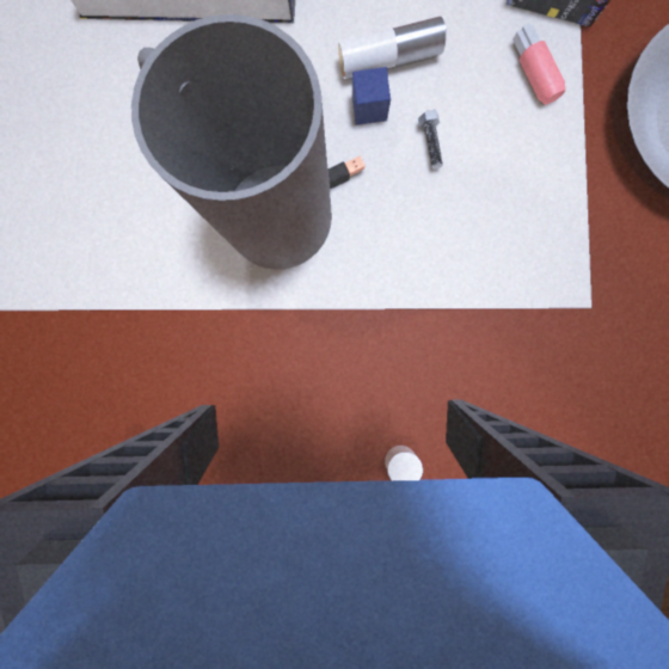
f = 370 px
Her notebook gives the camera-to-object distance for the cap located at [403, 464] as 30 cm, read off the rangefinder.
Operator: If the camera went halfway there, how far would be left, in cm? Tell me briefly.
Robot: Going by the figure you gave, it's 15 cm.
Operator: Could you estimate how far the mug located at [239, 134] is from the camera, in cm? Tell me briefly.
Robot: The mug located at [239, 134] is at a depth of 28 cm.
